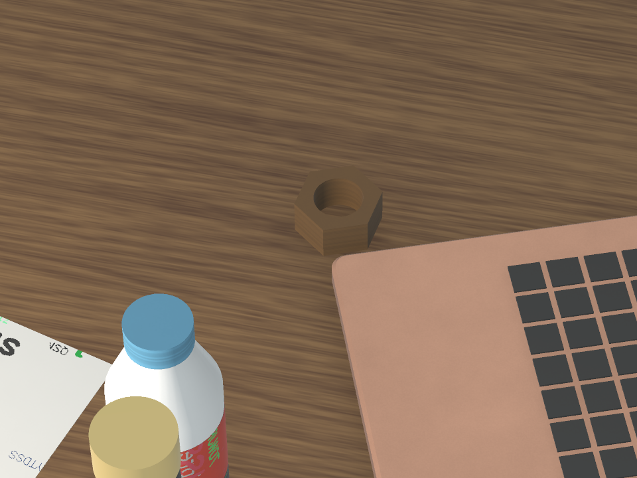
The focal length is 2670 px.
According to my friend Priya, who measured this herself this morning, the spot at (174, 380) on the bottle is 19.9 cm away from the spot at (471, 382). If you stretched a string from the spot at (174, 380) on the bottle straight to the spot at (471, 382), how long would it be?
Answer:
19.9 cm
